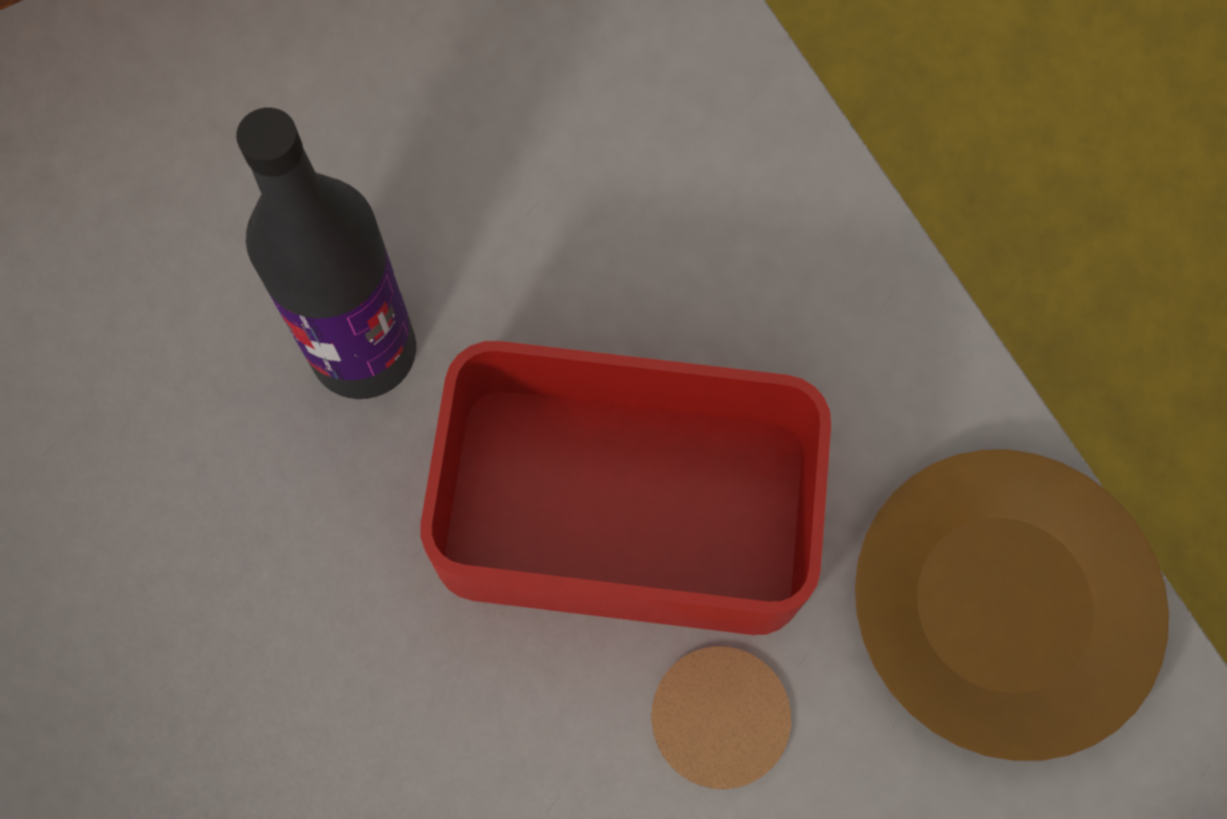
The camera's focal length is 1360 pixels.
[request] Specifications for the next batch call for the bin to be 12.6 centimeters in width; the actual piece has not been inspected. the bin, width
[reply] 16.7 centimeters
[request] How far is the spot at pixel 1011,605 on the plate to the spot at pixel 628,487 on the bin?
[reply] 26.9 centimeters
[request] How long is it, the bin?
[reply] 24.8 centimeters
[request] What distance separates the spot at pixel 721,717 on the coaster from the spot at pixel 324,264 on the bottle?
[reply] 38.5 centimeters
